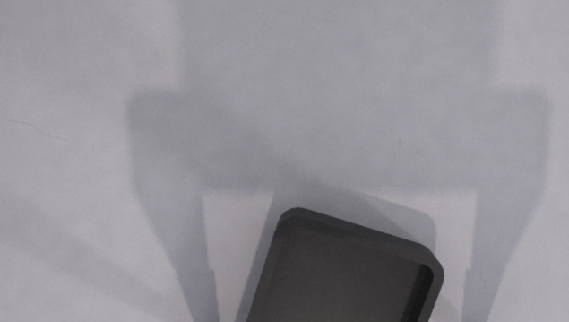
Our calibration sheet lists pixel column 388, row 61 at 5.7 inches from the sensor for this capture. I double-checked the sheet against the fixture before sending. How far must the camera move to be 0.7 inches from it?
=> It works out to 5 inches.
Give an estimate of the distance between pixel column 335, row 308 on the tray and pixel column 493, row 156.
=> It comes to 2.8 inches.
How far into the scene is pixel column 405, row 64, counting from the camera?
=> The camera is 5.7 inches from pixel column 405, row 64.
